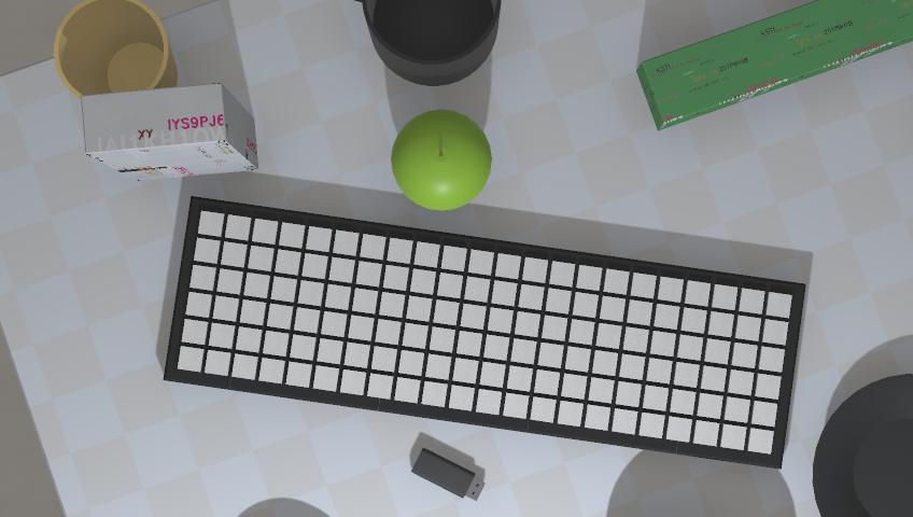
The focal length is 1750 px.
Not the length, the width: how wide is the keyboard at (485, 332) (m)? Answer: 0.129
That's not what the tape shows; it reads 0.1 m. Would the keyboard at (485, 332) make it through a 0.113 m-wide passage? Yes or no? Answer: Yes
